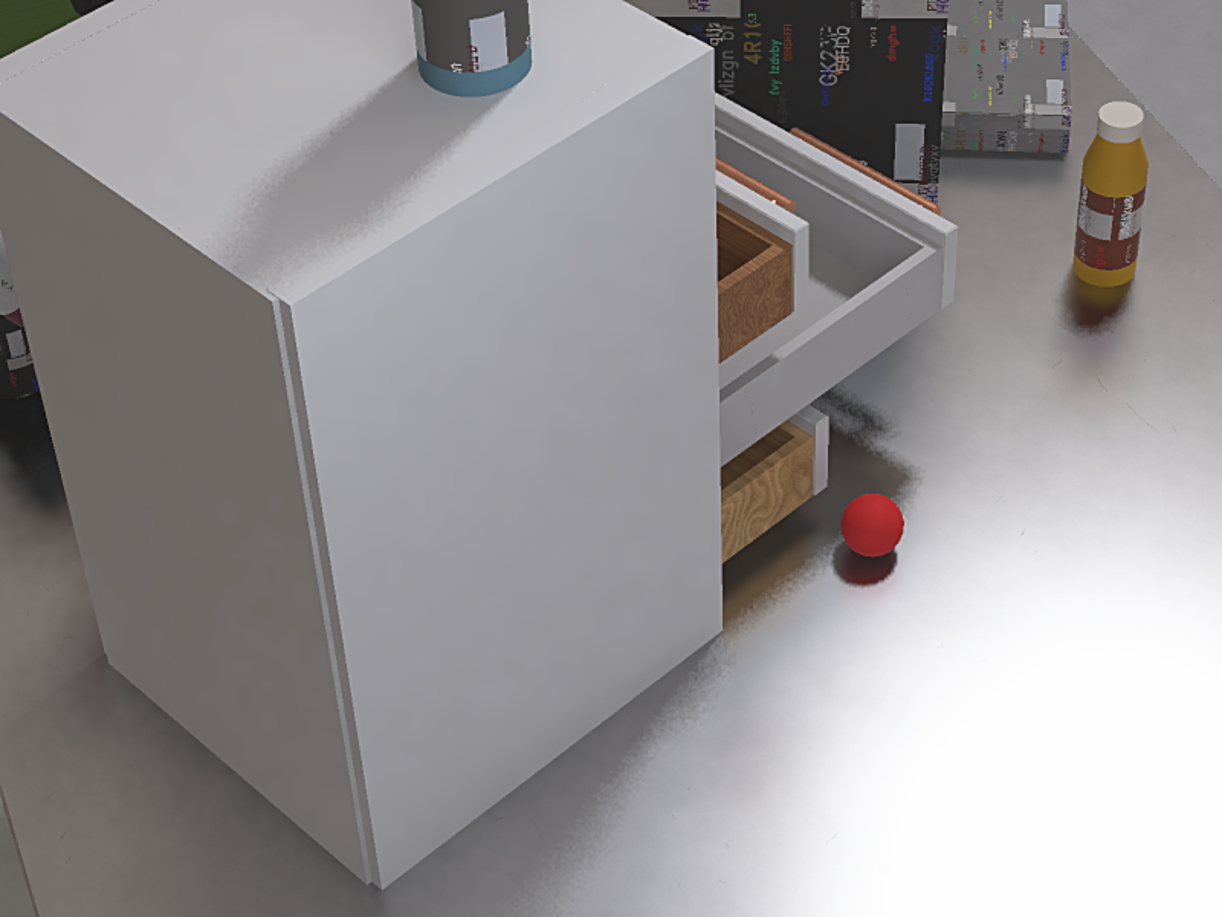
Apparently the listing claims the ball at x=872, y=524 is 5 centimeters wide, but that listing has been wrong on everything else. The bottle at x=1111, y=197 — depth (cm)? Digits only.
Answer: 184
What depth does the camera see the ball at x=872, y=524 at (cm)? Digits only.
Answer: 168
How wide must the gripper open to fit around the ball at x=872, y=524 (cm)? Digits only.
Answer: 4
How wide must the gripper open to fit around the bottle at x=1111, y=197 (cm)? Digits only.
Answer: 4
